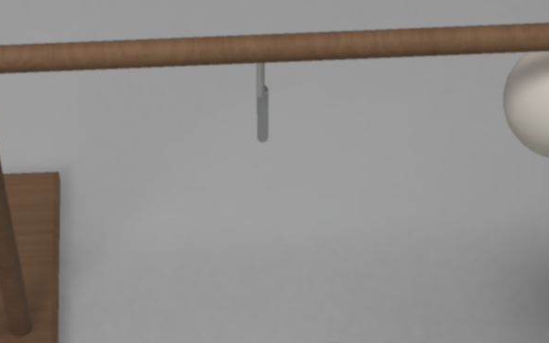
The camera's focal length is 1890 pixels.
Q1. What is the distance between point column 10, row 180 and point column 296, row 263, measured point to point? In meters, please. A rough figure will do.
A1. 0.13 metres

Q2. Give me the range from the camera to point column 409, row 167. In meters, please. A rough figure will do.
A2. 0.86 metres

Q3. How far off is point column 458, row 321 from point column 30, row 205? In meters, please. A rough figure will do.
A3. 0.19 metres

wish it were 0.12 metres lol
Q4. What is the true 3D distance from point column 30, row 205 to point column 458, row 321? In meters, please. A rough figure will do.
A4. 0.19 metres

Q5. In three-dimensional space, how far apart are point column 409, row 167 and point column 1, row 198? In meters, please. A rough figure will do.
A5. 0.22 metres

